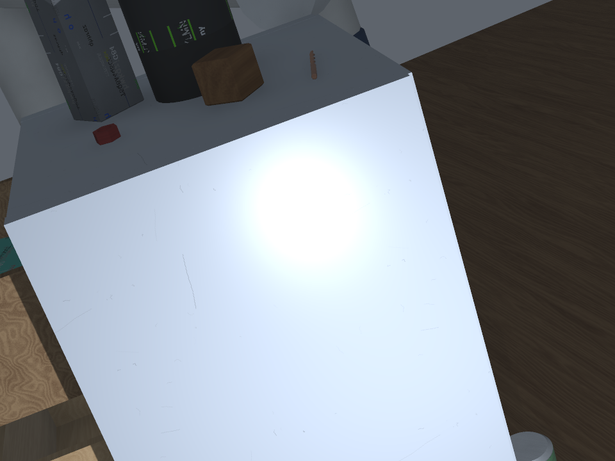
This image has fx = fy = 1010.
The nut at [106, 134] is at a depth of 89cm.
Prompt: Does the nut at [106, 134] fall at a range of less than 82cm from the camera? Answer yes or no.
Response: no

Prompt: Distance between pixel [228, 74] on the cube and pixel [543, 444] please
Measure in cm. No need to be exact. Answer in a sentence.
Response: The direct distance between pixel [228, 74] on the cube and pixel [543, 444] works out to 62cm.

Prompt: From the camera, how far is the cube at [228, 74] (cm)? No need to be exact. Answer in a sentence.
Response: The depth of the cube at [228, 74] is 88cm.

